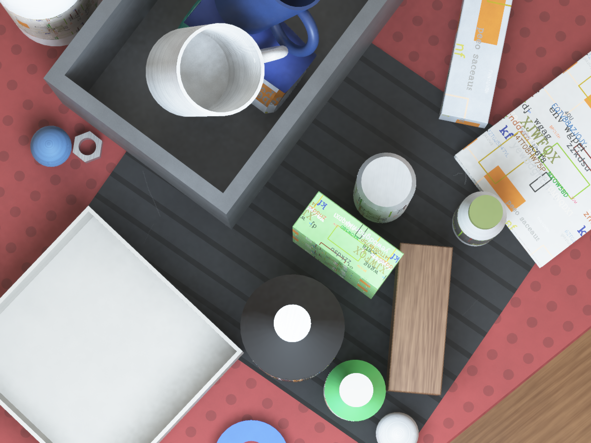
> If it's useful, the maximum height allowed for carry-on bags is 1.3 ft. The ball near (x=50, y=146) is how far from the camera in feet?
Roughly 7.2 ft.
